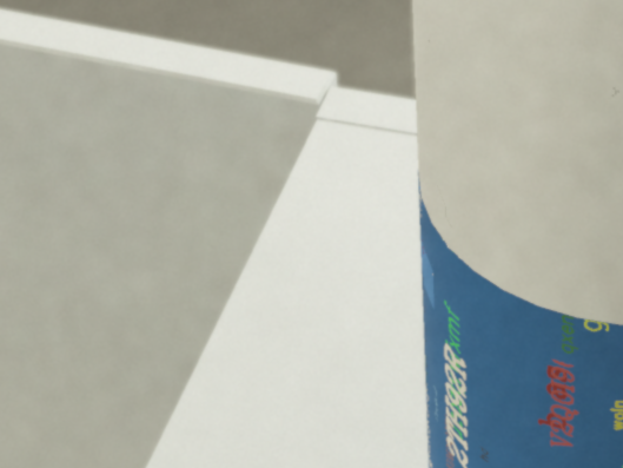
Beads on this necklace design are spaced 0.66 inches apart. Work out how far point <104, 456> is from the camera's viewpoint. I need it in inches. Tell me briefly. Estimated at 32 inches.
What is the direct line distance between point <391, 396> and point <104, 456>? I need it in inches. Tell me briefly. 9 inches or so.
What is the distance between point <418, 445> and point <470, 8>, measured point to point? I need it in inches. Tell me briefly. It's about 9 inches.
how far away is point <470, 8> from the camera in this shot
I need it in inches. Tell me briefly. 15 inches.
